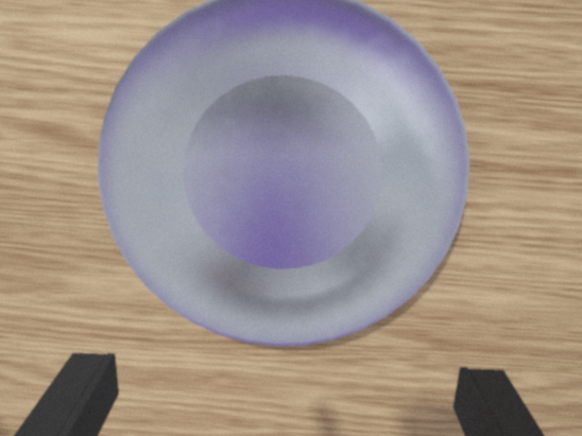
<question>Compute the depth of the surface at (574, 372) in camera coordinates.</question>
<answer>36.9 centimetres</answer>
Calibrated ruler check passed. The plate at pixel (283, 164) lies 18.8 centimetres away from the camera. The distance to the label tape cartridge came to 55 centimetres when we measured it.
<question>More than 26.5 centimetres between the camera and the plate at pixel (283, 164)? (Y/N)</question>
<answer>N</answer>
